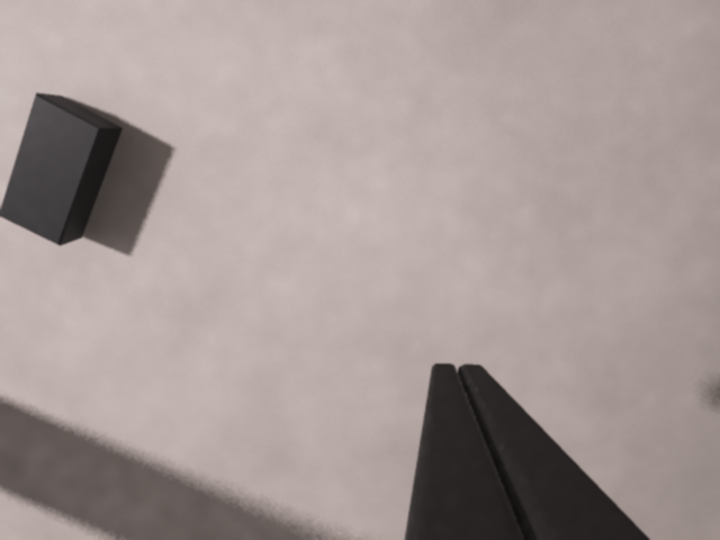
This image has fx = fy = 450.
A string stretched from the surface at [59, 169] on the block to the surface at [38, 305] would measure 0.076 metres.
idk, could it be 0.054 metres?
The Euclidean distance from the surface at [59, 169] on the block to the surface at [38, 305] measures 0.076 metres.
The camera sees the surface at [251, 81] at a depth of 0.187 metres.
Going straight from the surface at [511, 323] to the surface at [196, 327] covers 0.152 metres.
